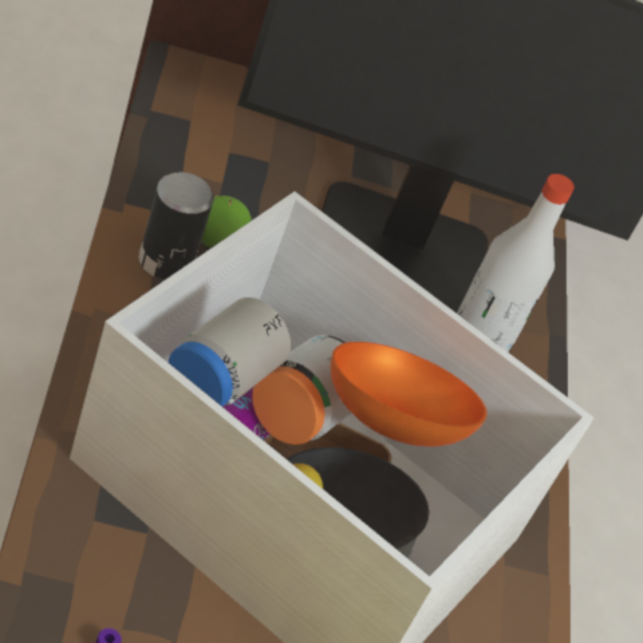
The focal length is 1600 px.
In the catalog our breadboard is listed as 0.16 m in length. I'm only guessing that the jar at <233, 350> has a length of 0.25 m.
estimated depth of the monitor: 1.86 m
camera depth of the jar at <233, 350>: 1.54 m
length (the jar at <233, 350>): 0.11 m
